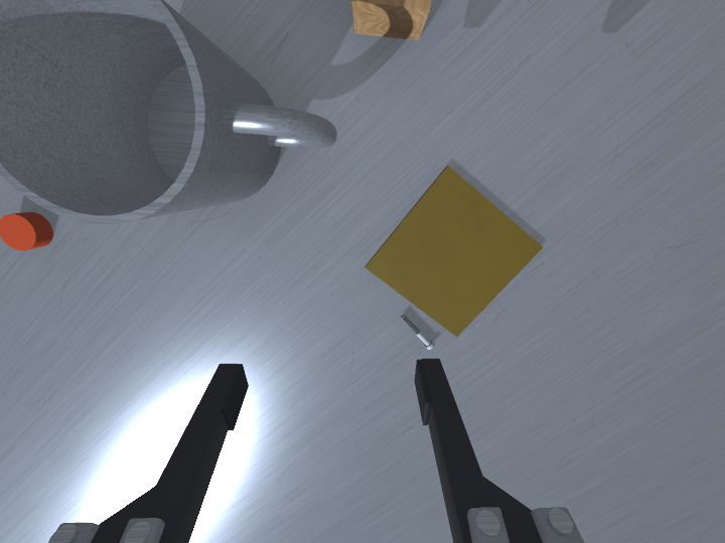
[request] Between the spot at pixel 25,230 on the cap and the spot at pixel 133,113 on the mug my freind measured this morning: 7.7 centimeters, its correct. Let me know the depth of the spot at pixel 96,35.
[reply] 9.9 centimeters
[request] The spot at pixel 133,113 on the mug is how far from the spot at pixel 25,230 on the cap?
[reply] 7.7 centimeters
